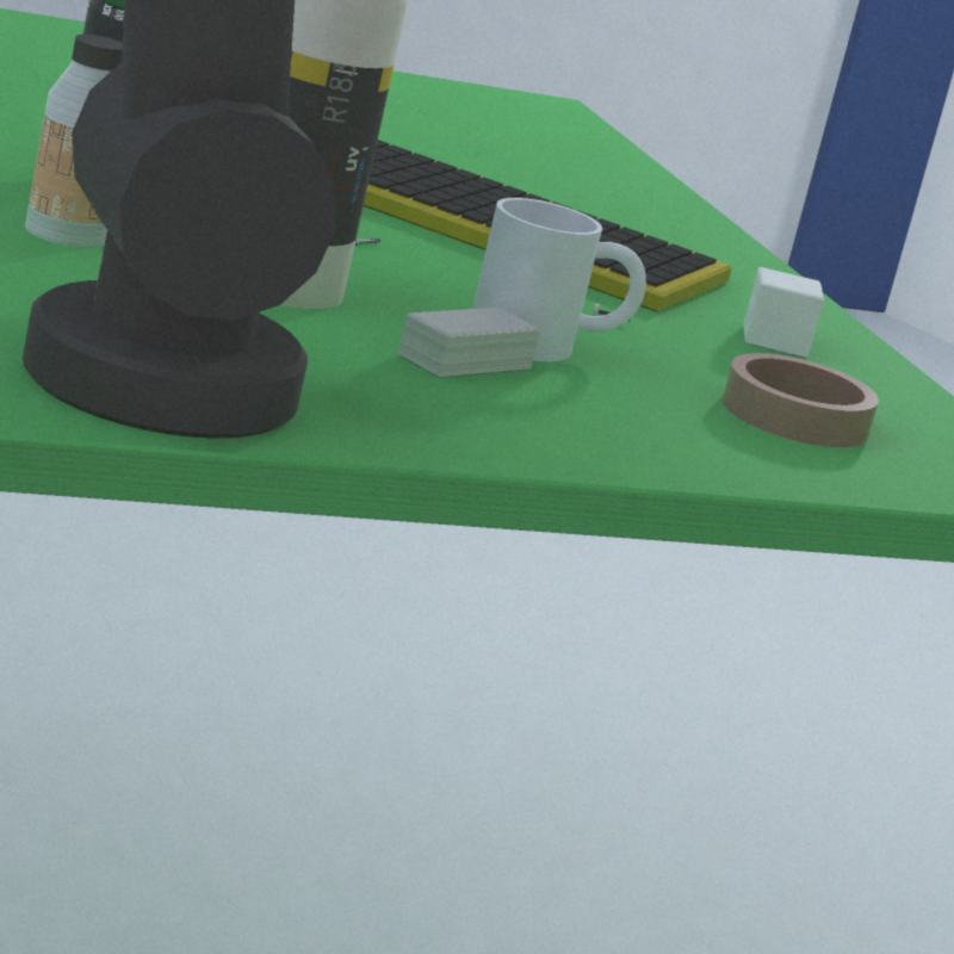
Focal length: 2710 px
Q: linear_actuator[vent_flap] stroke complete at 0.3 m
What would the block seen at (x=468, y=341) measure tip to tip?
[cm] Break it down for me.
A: Depth: about 158.9 cm
Opposite edges: (399, 347), (537, 338)
Span in pixels = sqrt((537 - 399)^2 + (347 - 338)^2) = 138 px
Physical span = depth * span in pixels / focal length = 158.9 * 138 / 2710 = 8.1 cm
